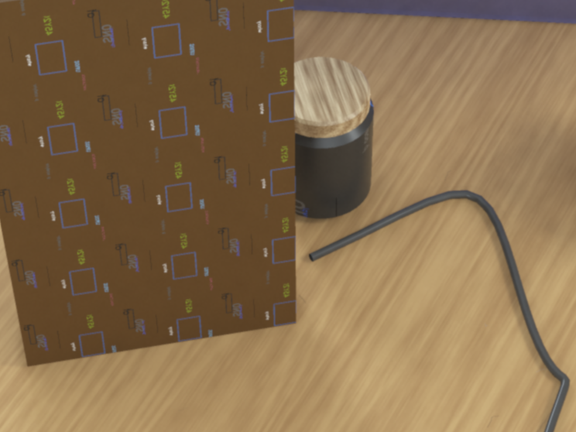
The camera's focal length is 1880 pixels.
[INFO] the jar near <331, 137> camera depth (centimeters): 123.9
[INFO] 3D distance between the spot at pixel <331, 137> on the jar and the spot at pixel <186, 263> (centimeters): 14
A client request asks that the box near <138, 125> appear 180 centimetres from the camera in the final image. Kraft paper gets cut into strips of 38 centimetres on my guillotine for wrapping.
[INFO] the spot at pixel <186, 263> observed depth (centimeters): 117.1
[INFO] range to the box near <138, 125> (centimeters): 107.3
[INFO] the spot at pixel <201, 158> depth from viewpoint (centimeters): 110.3
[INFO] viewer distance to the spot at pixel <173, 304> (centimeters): 119.8
